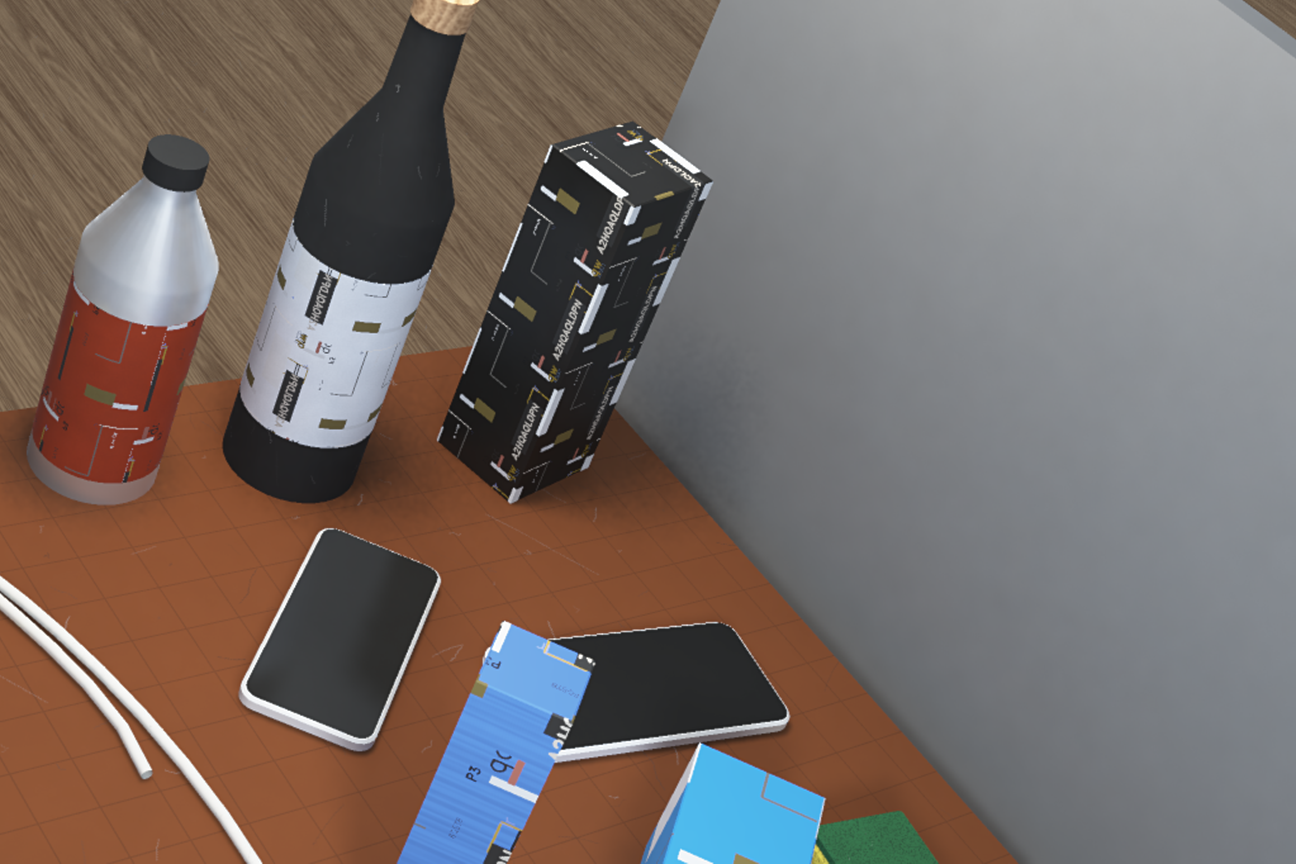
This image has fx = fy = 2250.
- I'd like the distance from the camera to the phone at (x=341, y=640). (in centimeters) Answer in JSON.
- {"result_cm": 113.1}
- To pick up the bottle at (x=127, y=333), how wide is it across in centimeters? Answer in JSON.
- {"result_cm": 6.6}
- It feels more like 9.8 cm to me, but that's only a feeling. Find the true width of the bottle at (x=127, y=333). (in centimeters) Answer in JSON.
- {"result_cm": 6.6}
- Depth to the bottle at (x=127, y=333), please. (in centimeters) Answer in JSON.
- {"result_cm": 110}
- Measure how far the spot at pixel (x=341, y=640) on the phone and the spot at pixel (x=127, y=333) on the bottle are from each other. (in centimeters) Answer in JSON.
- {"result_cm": 18.7}
